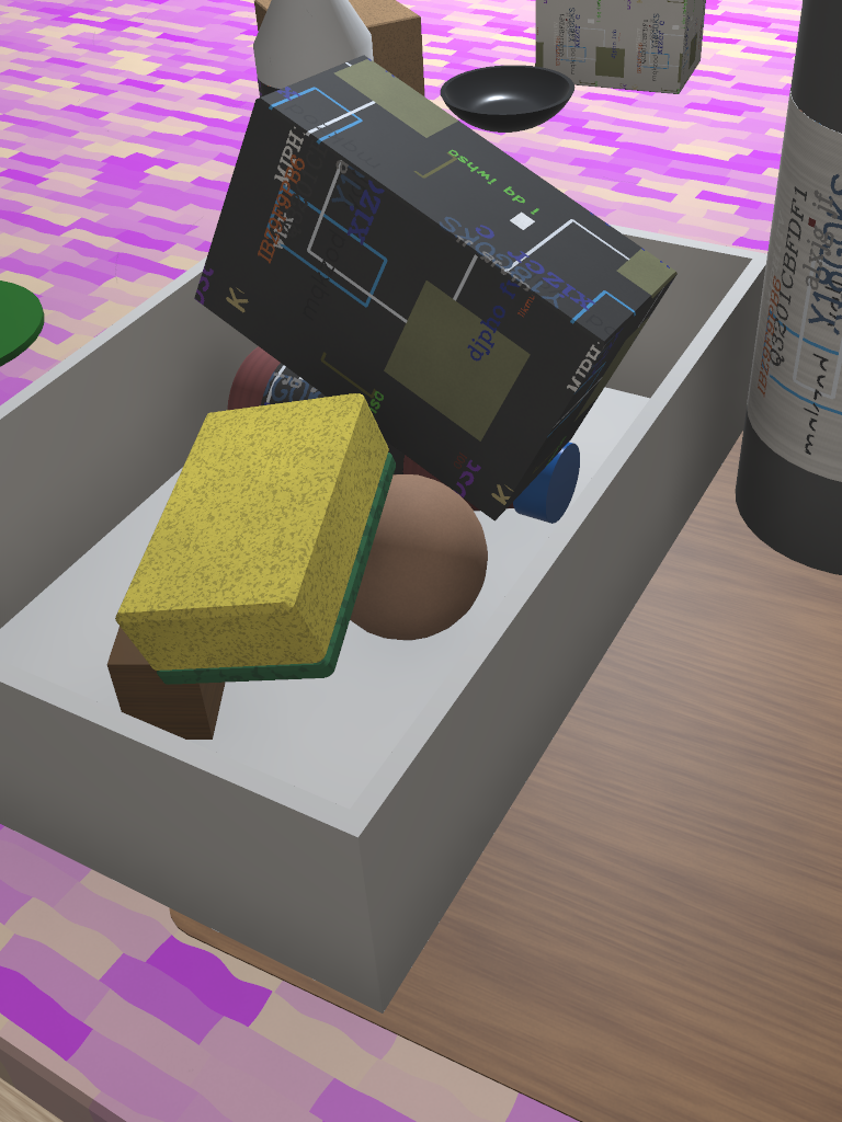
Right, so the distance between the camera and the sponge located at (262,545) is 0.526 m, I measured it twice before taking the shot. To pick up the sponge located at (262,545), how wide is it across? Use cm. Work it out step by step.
Distance from the camera = 52.6 cm (from the question)
Edge pixels: (163, 509), (364, 569)
Apparent size = √((364 - 163)² + (569 - 509)²) = 210 px
Focal length ≈ 1260 px
Physical size = distance from the camera × apparent size / focal length = 52.6 × 210 / 1260 = 8.8 cm
